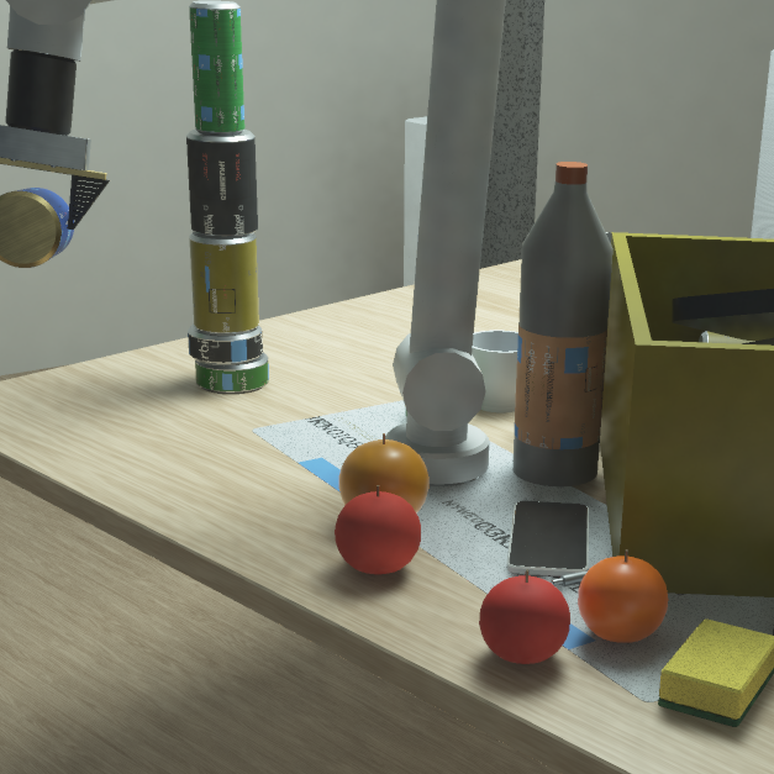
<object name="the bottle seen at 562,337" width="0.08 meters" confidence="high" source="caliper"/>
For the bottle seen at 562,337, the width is 0.08 meters.
